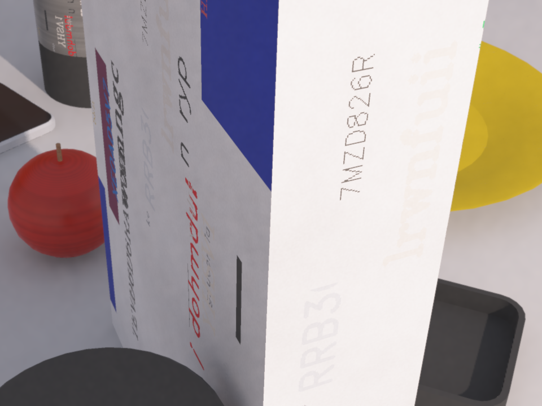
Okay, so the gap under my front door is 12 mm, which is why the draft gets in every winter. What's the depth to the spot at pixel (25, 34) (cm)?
~73.2 centimetres
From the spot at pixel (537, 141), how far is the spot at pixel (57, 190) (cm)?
~31.1 centimetres
